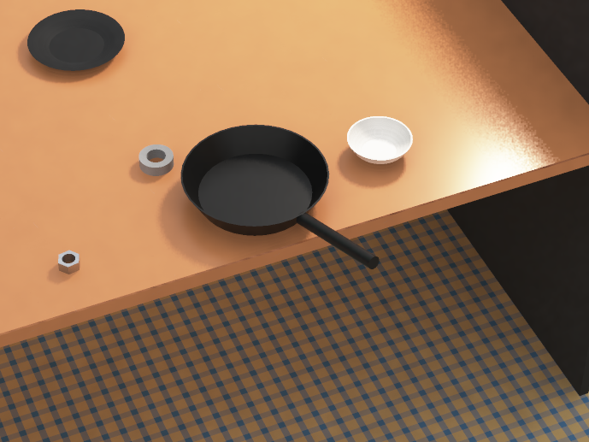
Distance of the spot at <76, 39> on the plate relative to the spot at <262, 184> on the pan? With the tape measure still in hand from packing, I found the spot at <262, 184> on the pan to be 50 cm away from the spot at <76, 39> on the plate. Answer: 50 cm
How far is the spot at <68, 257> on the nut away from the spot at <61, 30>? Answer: 57 cm
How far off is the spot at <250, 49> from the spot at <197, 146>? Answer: 32 cm
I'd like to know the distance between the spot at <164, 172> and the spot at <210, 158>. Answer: 8 cm
